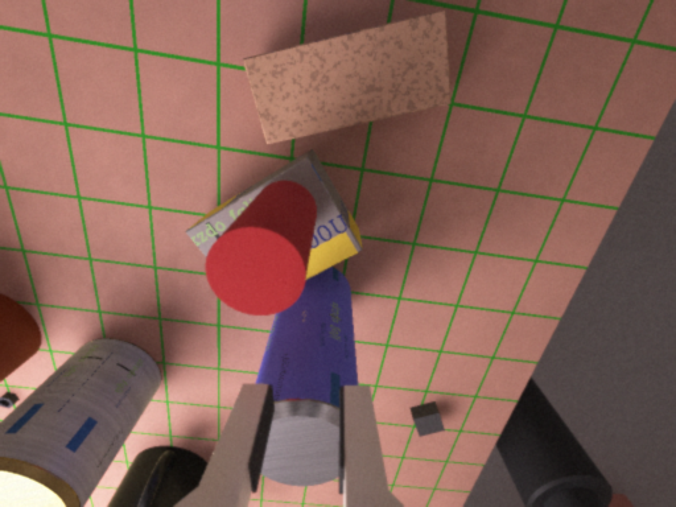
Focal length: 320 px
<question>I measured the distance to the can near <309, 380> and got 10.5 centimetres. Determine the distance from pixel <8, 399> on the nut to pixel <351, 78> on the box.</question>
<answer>30.7 centimetres</answer>
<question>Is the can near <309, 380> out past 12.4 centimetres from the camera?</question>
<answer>no</answer>
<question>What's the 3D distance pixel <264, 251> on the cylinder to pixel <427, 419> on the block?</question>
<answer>20.3 centimetres</answer>
